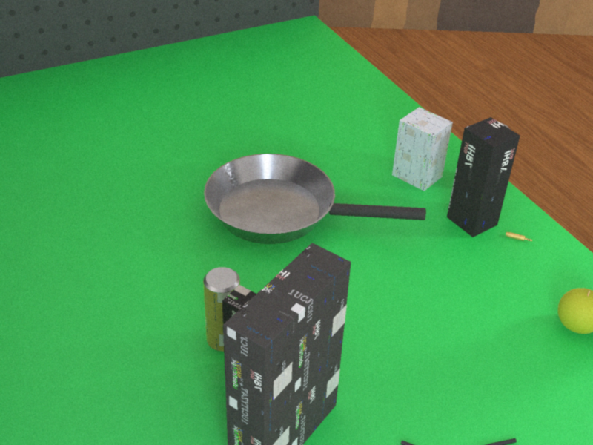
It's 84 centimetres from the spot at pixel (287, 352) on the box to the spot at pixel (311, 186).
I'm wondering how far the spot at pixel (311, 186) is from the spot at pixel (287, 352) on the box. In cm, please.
84 centimetres.
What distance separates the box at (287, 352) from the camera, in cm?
Around 119.5 centimetres.
